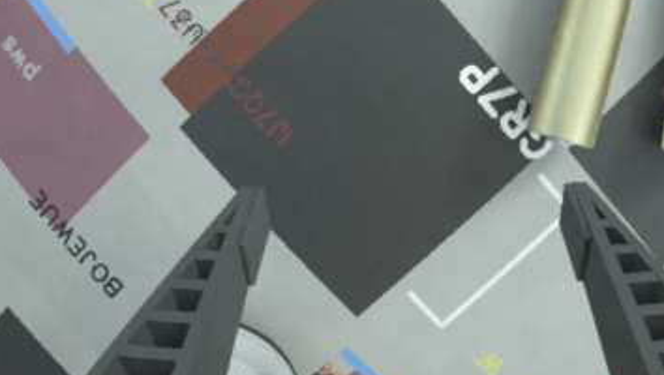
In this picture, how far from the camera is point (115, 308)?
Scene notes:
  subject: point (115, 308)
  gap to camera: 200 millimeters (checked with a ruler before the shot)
200 millimeters
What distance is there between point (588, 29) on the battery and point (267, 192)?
104 millimeters
